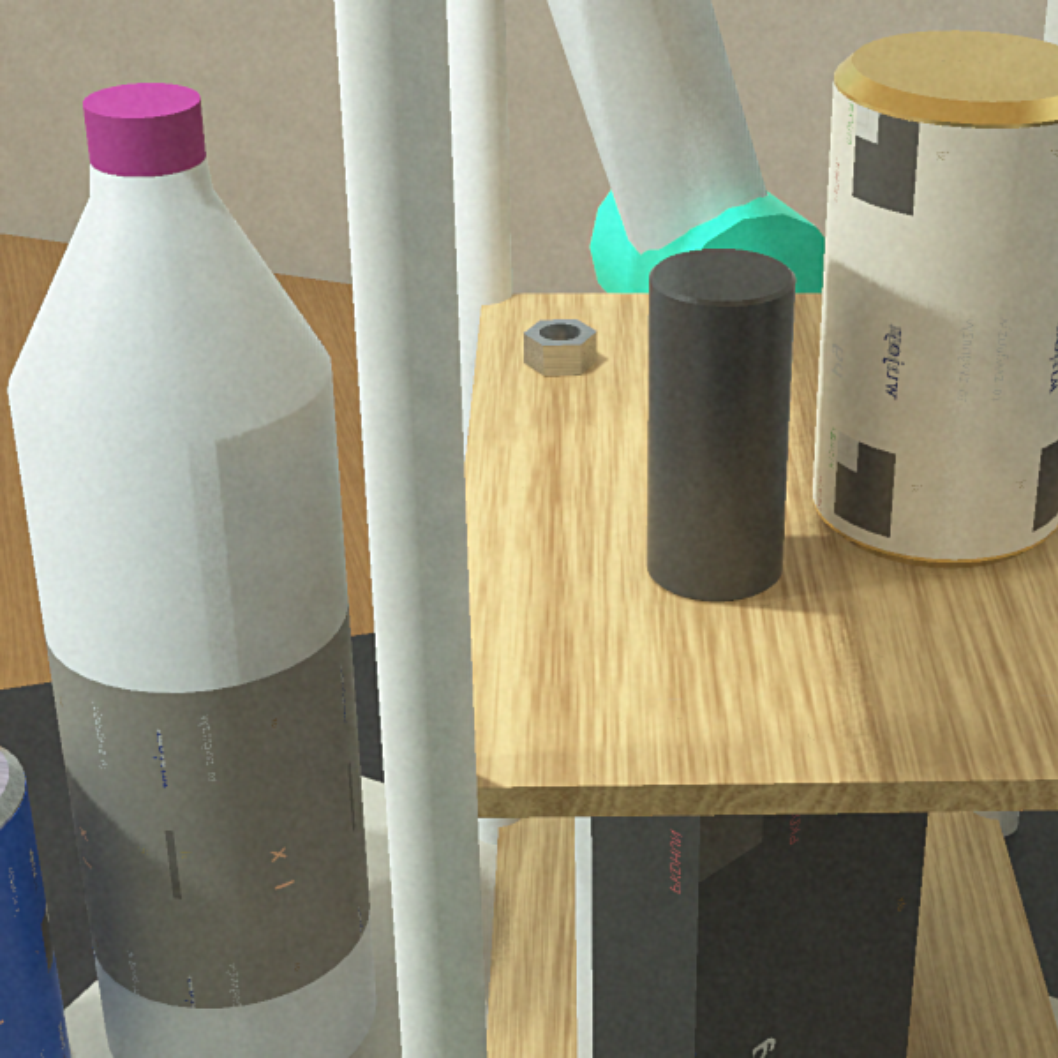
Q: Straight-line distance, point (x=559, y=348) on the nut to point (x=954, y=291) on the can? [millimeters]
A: 167 millimetres
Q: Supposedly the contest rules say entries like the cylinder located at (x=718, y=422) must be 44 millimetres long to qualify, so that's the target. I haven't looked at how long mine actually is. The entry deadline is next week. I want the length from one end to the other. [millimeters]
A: 85 millimetres
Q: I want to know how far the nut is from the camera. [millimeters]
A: 631 millimetres
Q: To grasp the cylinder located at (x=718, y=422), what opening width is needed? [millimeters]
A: 34 millimetres
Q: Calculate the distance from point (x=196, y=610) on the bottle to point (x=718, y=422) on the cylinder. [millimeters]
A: 171 millimetres
